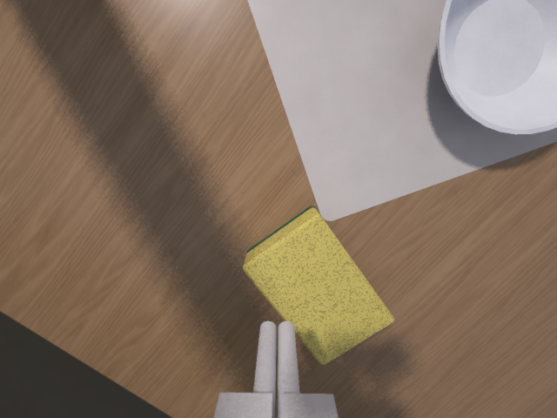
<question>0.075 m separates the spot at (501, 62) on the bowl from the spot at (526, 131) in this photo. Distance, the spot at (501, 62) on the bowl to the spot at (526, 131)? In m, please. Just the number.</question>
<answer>0.075</answer>
